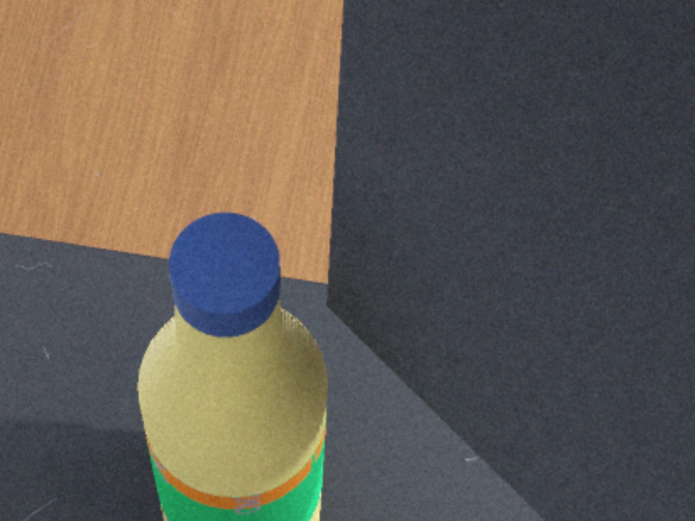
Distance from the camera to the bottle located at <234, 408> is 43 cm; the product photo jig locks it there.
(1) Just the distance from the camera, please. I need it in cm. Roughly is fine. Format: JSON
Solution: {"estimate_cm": 43}
